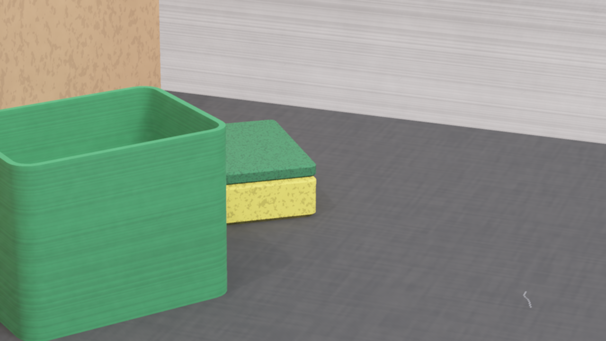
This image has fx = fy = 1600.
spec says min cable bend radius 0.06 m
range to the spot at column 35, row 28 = 0.711 m
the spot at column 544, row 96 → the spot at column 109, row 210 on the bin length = 0.442 m
